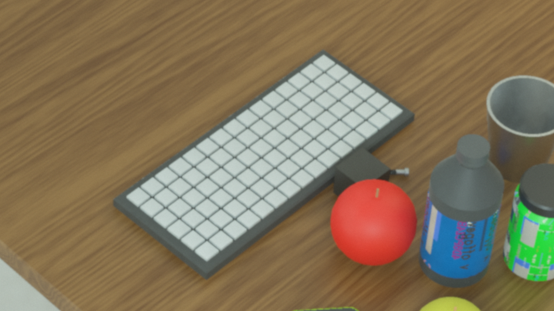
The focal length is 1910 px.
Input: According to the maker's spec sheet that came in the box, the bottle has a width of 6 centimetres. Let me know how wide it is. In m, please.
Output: 0.06 meters
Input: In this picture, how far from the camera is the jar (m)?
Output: 1.6 meters
